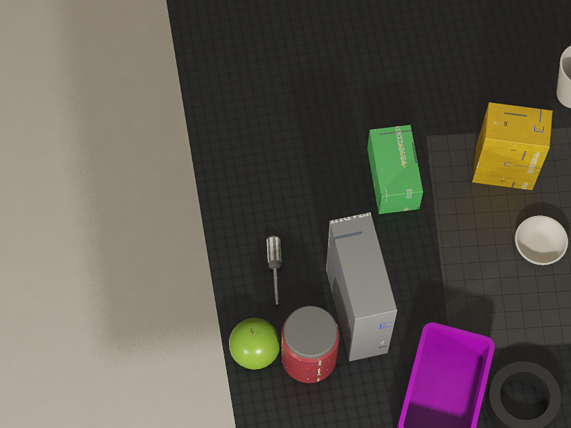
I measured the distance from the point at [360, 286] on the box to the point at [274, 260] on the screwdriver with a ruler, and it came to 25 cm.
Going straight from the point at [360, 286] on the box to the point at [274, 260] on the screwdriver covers 25 cm.
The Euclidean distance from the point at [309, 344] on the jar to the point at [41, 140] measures 149 cm.
